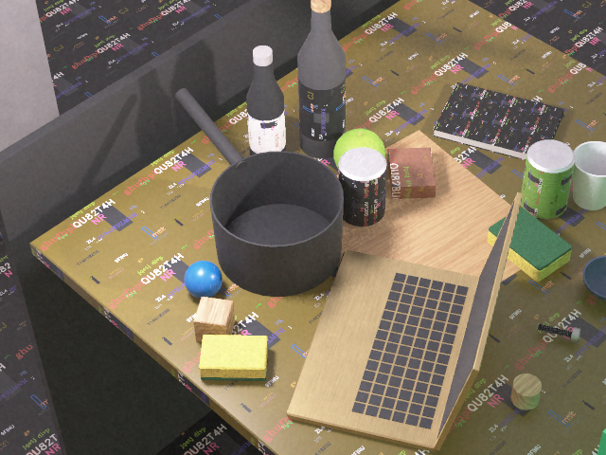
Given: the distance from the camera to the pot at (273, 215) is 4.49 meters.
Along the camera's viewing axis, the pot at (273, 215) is 4.49 meters out.
